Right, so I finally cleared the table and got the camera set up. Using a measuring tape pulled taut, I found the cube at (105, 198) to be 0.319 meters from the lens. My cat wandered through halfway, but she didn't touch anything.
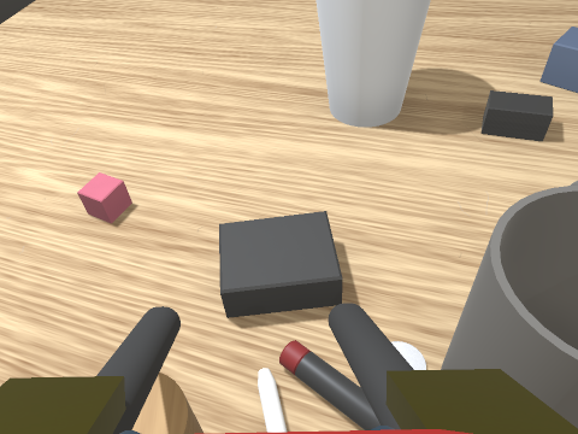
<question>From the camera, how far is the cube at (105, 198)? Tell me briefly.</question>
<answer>0.319 meters, as you mentioned.</answer>
